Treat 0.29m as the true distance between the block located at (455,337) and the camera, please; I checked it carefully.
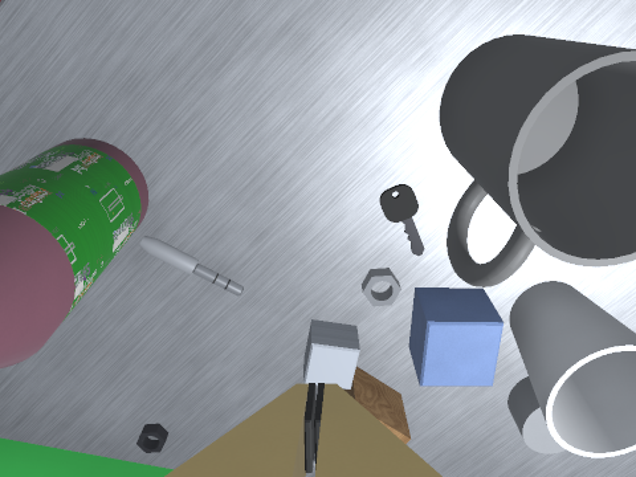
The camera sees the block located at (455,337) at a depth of 0.29m.
